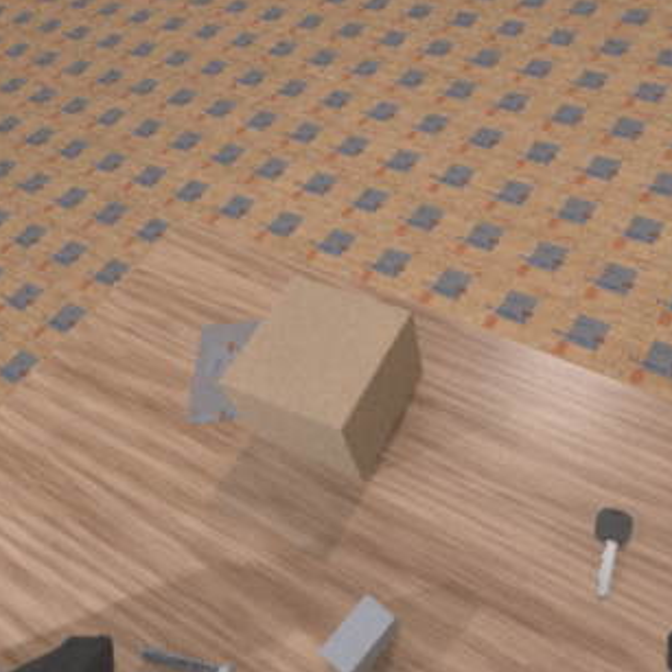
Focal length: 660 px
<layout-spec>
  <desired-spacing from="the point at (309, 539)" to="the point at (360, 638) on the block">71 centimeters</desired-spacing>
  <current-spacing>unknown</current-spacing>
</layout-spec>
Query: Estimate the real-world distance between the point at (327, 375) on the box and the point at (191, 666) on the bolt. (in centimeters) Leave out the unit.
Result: 17.7
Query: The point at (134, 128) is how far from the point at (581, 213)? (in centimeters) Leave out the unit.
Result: 147.4
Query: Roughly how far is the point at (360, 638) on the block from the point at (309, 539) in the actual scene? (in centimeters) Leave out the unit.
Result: 7.7
